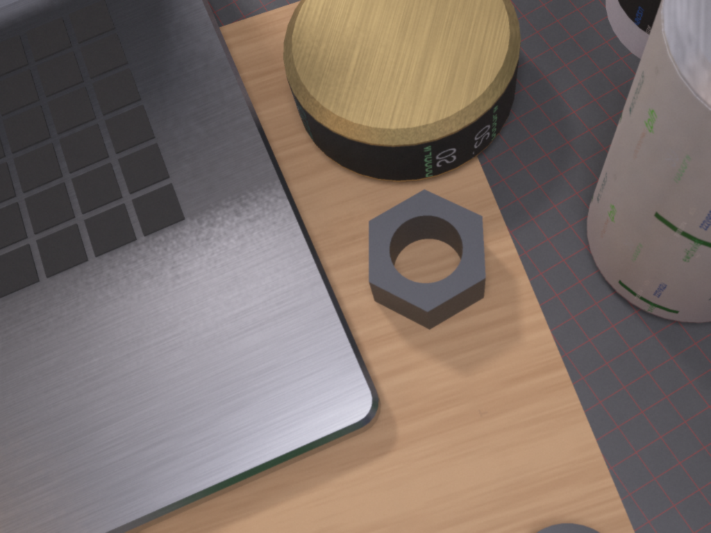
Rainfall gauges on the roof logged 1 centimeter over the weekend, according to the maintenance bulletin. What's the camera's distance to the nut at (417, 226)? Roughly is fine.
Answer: The nut at (417, 226) sits about 28 centimeters away.
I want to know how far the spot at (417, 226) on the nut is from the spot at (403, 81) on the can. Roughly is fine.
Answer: Estimated: 5 centimeters.
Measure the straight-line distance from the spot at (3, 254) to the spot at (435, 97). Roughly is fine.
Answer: Approximately 17 centimeters.
